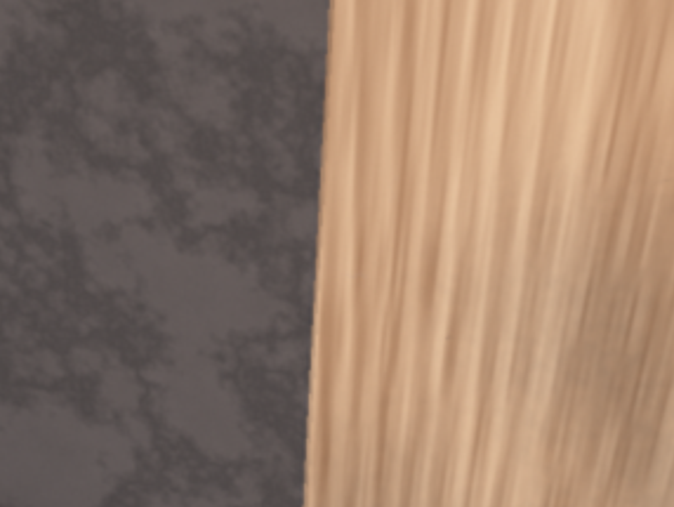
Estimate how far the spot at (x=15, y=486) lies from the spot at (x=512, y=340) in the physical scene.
140.9 cm

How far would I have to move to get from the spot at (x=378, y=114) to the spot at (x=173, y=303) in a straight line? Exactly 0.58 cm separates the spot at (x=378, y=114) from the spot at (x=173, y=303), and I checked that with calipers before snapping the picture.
Roughly 111.5 cm. The 0.58 cm figure must have the wrong number or unit.

